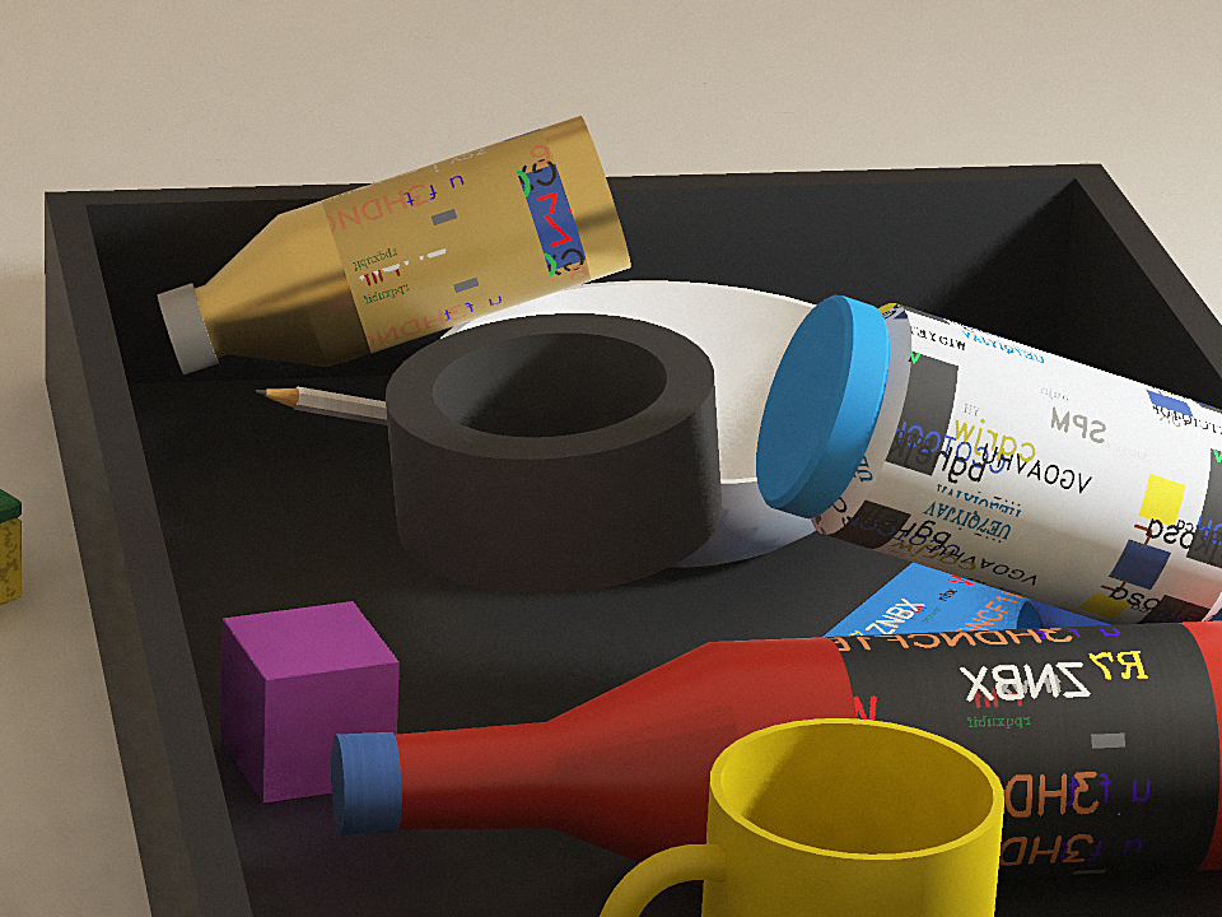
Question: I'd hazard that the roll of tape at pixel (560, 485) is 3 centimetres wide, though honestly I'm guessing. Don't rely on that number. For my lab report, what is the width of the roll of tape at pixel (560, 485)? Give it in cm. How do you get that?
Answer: Depth ~ 156.8 cm
Opposite edges: (390, 463), (717, 443)
Span in pixels = sqrt((717 - 390)**2 + (463 - 443)**2) = 328 px
Focal length ~ 4900 px
Actual span = depth * span in pixels / focal length = 156.8 * 328 / 4900 = 10.5 cm
